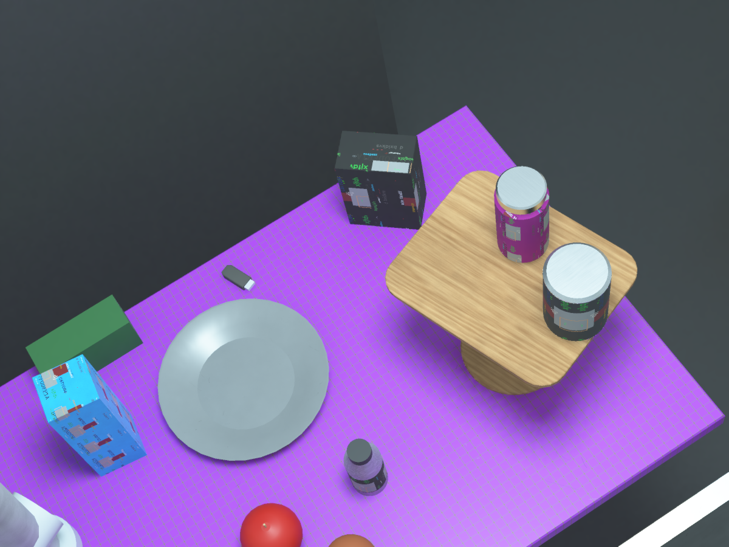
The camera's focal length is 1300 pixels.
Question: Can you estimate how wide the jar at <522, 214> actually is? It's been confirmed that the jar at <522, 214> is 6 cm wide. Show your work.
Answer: Real size = 6.0 cm (your figure)
So the width is 6.0 cm.
